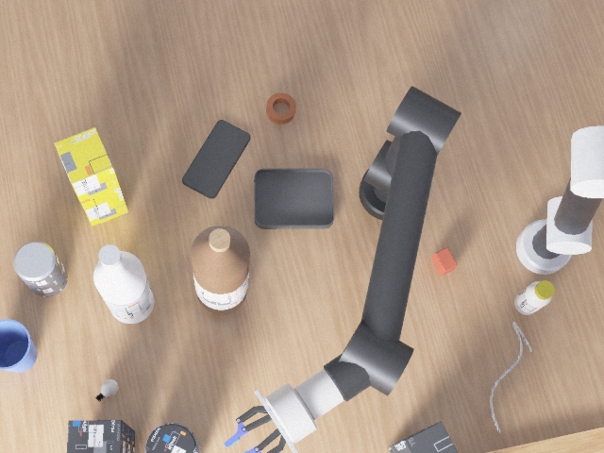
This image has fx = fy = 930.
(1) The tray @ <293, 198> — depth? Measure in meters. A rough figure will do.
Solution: 1.7
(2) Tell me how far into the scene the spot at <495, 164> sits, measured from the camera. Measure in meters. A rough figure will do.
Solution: 1.7
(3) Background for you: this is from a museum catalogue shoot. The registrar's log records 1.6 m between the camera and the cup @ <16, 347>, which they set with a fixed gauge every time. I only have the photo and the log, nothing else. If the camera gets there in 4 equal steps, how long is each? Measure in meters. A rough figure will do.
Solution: 0.4
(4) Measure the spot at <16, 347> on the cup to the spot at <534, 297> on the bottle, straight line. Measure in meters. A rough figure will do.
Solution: 0.9
